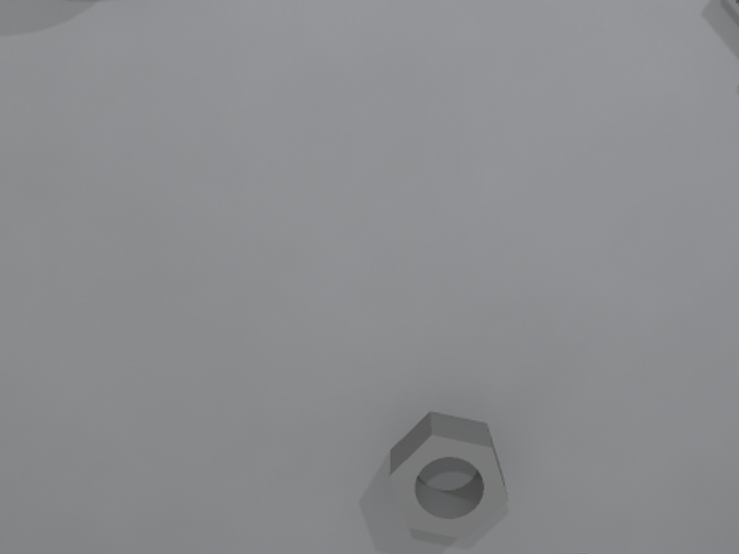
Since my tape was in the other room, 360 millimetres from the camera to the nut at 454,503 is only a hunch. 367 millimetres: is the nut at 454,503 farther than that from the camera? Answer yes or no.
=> No
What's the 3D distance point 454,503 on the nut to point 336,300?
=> 75 millimetres
